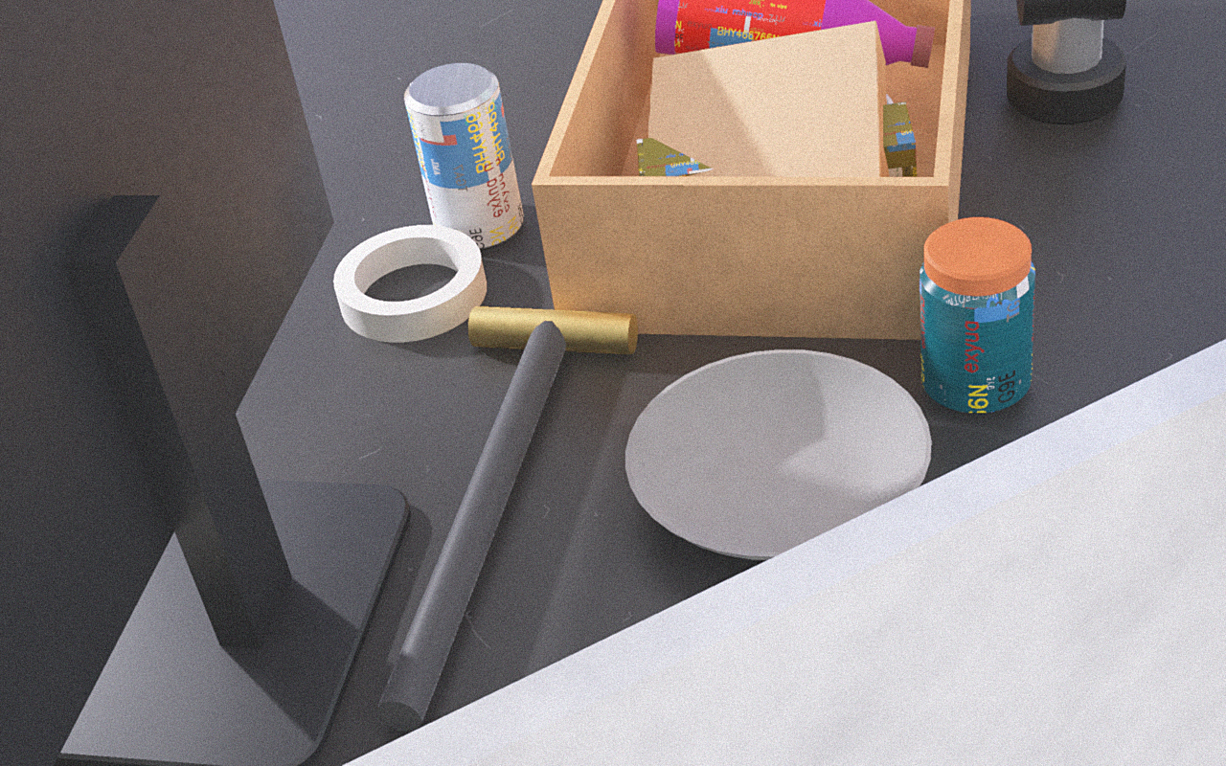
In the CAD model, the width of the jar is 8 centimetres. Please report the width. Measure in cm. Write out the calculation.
Physical span ≈ 8.0 cm, as given
Answer: 8.0 cm
